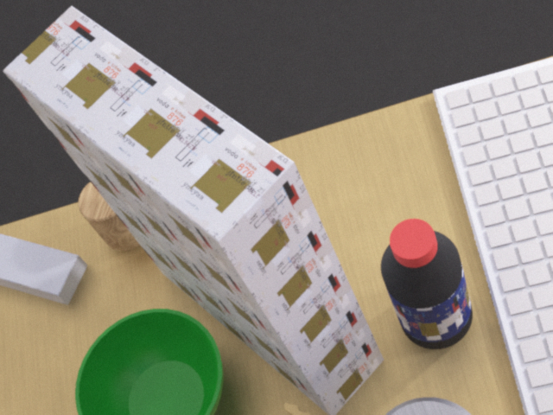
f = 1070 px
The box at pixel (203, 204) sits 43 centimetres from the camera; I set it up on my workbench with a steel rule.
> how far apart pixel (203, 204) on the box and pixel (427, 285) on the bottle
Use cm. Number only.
16
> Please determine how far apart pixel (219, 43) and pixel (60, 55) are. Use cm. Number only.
114
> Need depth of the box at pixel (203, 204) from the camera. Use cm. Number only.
43
